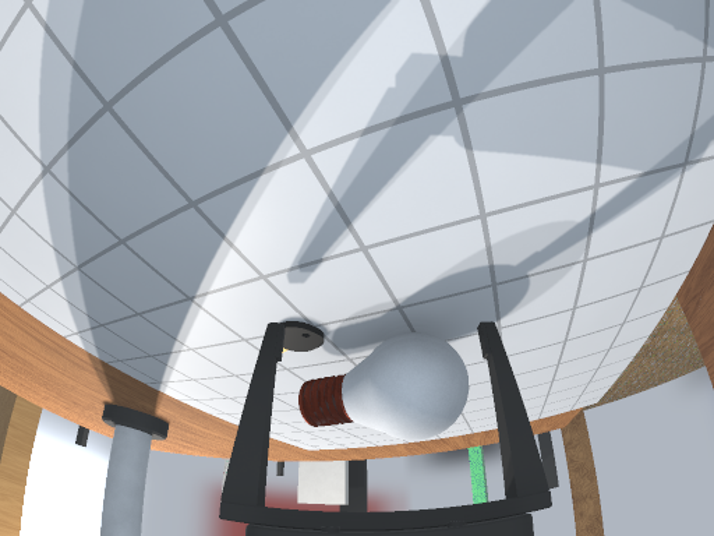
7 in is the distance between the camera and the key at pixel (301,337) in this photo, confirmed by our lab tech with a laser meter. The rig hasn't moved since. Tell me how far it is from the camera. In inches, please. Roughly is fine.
7

